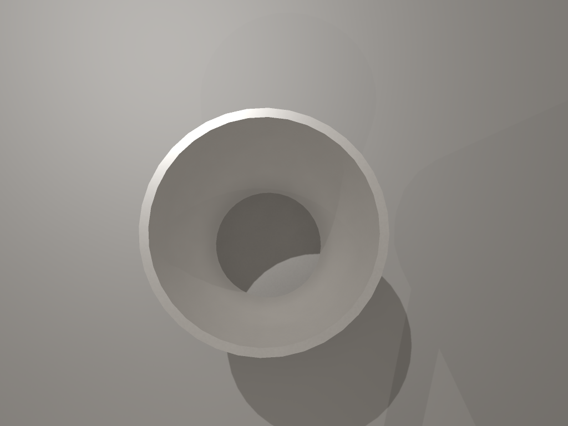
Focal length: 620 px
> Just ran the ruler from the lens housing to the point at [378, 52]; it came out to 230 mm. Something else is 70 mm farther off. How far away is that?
That comes to 300 mm.
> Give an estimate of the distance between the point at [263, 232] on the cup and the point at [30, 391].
The straight-line distance between the point at [263, 232] on the cup and the point at [30, 391] is 98 mm.
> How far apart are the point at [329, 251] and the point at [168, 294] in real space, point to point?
Straight-line distance, the point at [329, 251] to the point at [168, 294]: 71 mm.
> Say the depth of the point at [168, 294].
The point at [168, 294] sits 147 mm from the camera.
